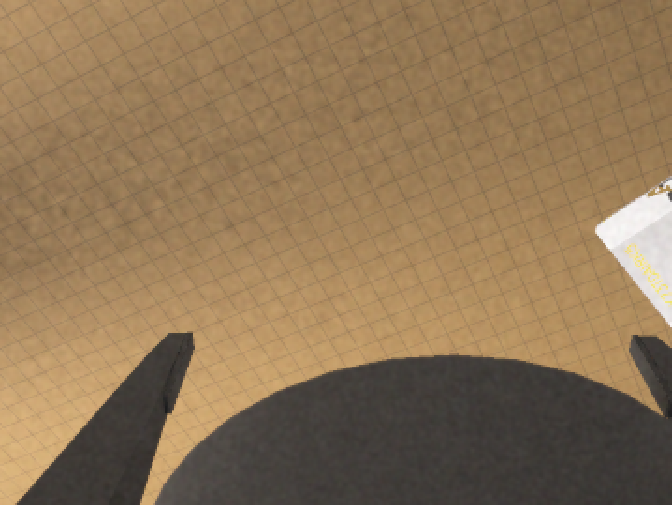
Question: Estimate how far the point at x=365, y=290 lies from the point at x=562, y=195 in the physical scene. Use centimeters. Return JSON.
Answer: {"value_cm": 7.5}

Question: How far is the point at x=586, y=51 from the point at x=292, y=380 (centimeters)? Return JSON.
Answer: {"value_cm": 15.7}

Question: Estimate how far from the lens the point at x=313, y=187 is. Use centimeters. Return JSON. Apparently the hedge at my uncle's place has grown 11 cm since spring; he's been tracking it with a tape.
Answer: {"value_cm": 23.7}

